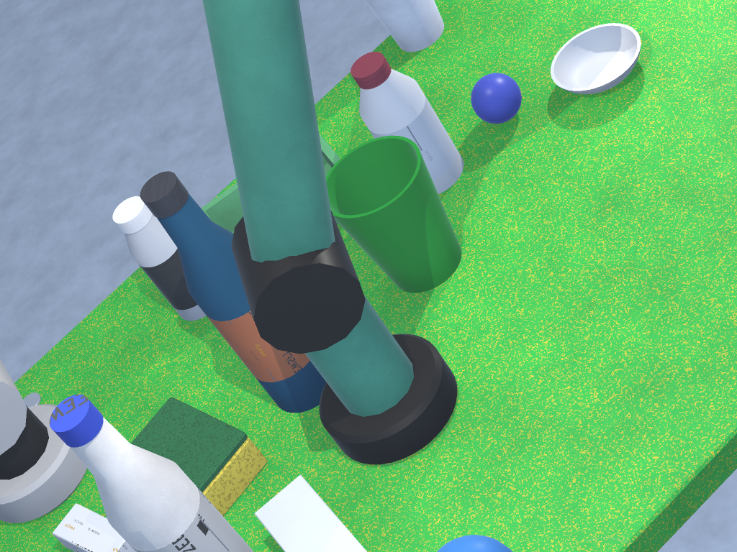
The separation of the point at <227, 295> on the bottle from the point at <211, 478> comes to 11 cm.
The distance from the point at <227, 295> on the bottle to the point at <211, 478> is 11 cm.
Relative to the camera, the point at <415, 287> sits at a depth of 111 cm.
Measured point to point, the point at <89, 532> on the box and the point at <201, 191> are 135 cm apart.
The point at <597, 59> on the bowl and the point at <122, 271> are 128 cm apart.
